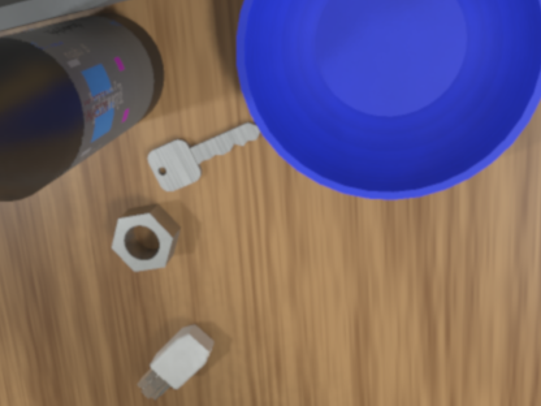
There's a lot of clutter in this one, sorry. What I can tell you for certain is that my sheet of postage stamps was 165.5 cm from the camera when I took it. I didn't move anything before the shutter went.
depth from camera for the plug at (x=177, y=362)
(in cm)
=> 34.4
